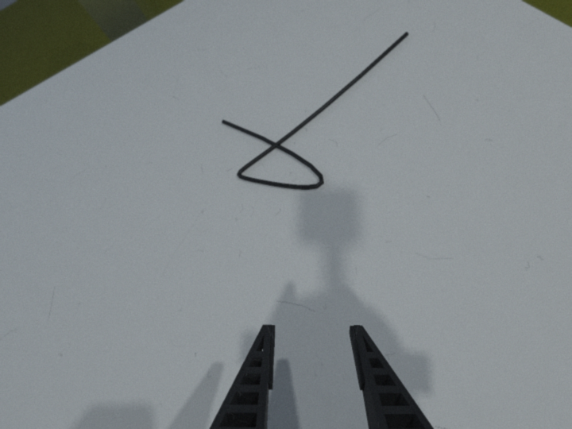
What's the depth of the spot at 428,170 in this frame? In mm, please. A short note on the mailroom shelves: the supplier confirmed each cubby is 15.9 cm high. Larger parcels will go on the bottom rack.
254 millimetres
